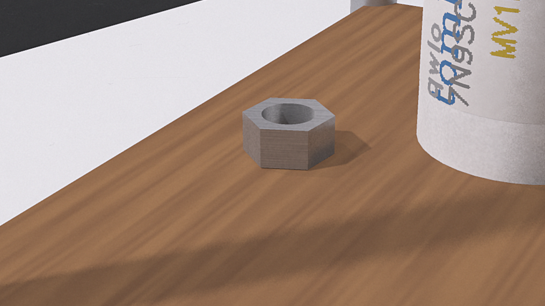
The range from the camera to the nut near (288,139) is 10 in.
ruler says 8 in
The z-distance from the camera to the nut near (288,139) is 8 in.
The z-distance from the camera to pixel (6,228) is 7 in.
